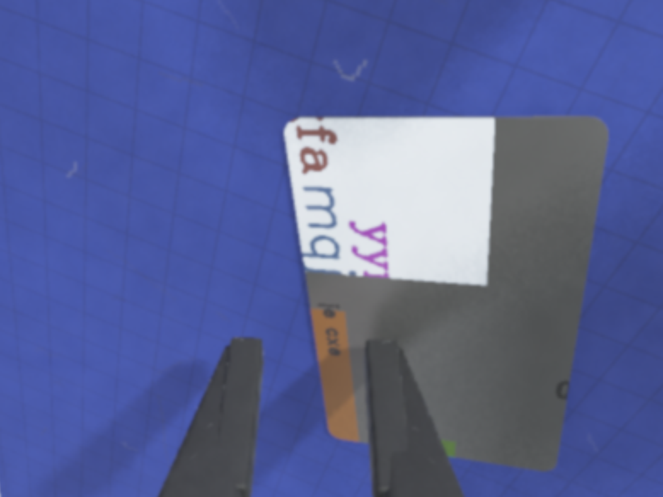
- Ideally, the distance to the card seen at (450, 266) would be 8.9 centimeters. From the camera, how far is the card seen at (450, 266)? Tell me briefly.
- About 11.9 centimeters.
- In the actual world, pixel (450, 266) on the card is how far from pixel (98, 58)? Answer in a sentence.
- The distance is about 7.8 centimeters.
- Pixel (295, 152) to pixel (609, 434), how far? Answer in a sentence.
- My estimate is 9 centimeters.
